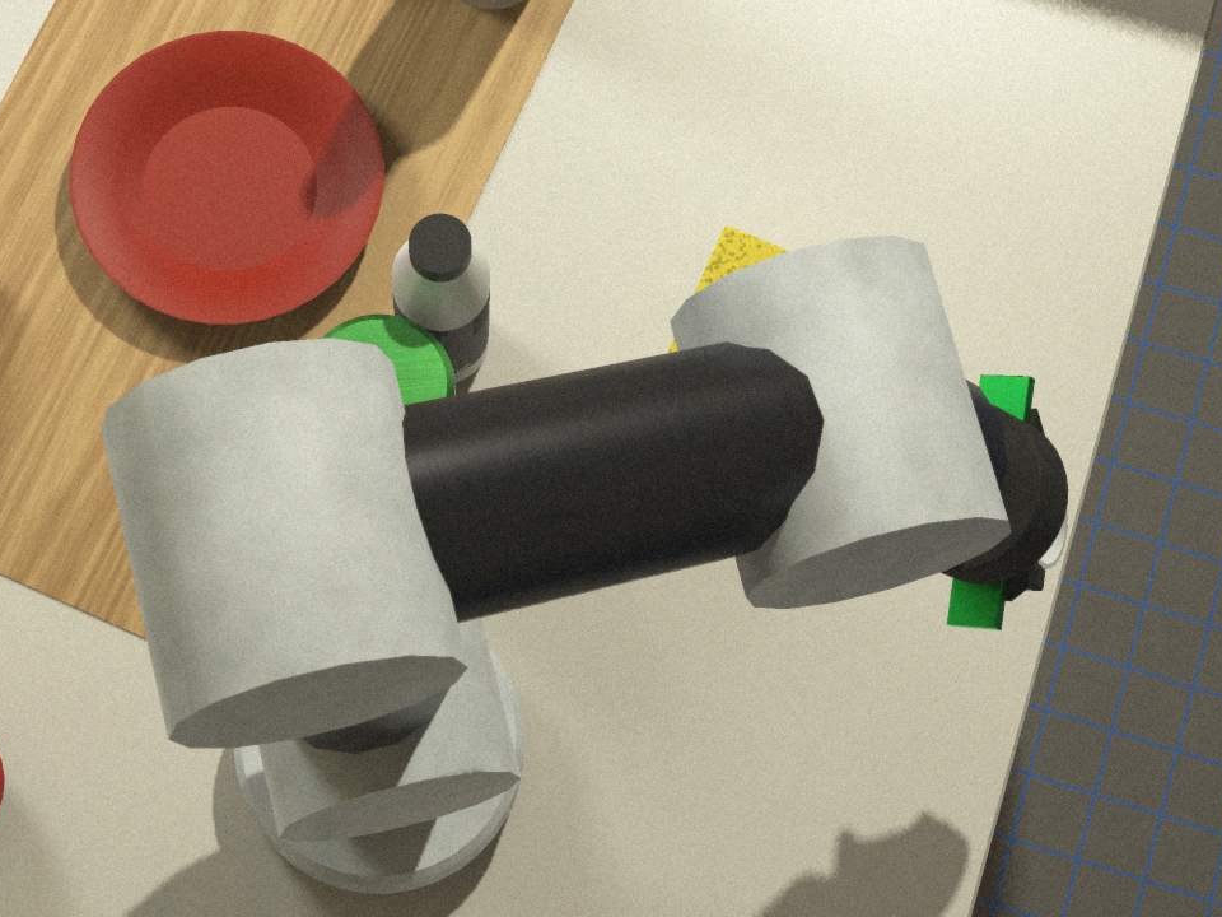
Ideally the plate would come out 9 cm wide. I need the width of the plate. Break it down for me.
Depth ≈ 154.4 cm
Endpoints: (78, 226), (375, 127)
Span in the image = √((375 - 78)² + (226 - 127)²) = 313 px
Focal length ≈ 2970 px
Physical span = depth × span in the image / focal length = 154.4 × 313 / 2970 = 16.3 cm
